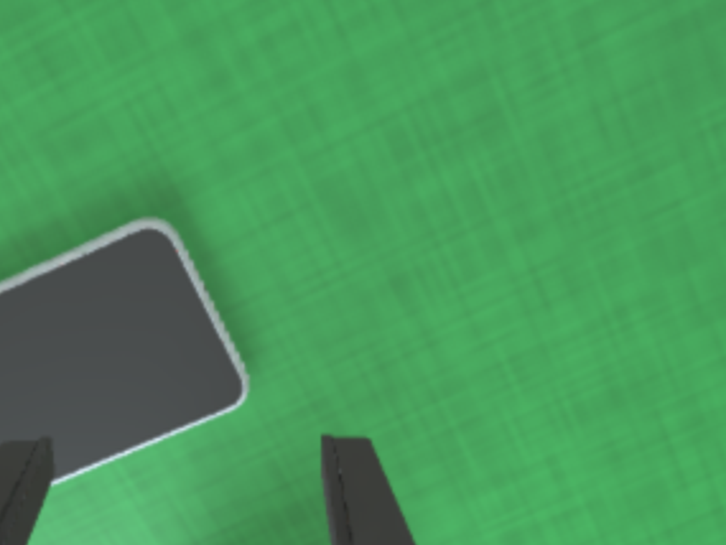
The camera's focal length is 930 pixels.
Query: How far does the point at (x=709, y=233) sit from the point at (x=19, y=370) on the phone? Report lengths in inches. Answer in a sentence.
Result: The straight-line distance between the point at (x=19, y=370) on the phone and the point at (x=709, y=233) is 9.5 inches.
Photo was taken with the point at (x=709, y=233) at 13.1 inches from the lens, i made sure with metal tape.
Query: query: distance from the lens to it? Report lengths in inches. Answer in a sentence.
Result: The scene depth at the point at (x=709, y=233) is 13.1 inches.
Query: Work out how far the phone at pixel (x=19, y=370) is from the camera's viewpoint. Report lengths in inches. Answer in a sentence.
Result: Relative to the camera, the phone at pixel (x=19, y=370) sits at a depth of 12 inches.
